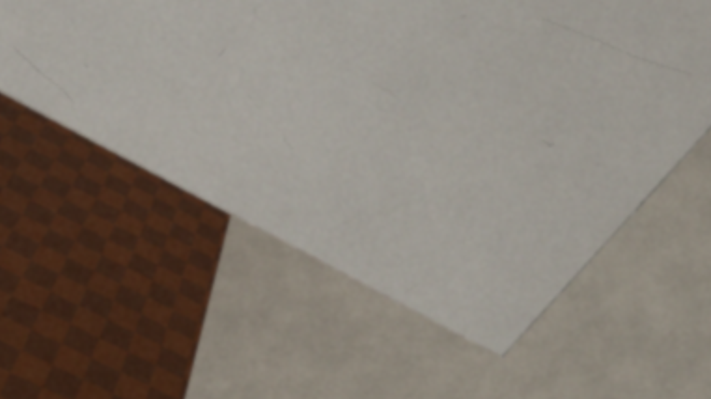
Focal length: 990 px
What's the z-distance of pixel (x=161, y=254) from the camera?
Pixel (x=161, y=254) sits about 0.801 meters away.
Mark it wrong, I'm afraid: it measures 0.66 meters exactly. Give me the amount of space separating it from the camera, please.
Depth: 0.66 meters.
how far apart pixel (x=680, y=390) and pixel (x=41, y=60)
It comes to 1.169 meters.
